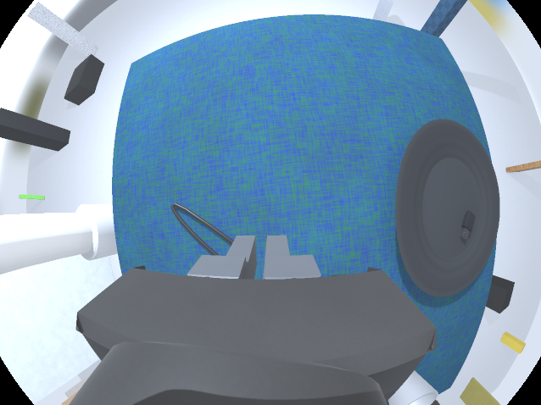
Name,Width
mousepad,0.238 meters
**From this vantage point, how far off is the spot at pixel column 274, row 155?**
0.192 meters.

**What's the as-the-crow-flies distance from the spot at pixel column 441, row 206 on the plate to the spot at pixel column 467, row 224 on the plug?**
0.053 meters.

